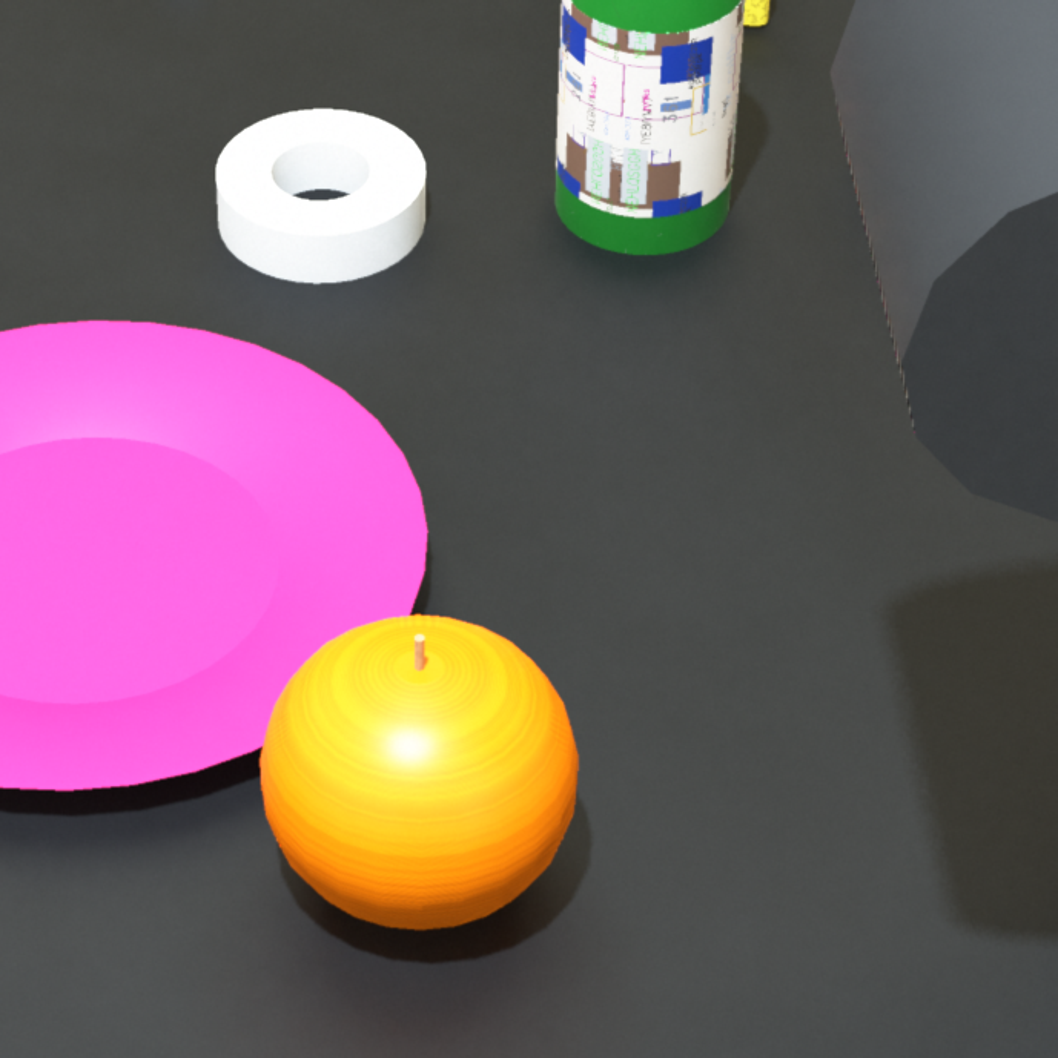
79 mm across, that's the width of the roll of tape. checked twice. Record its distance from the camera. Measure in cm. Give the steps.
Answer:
Physical size ~ 7.9 cm (as stated)
Endpoints: (217, 195), (424, 195)
Size in the image = 424 - 217 = 207 px
Focal length ~ 3520 px
Distance from the camera = focal length * physical size / size in the image = 3520 * 7.9 / 207 = 134.3 cm
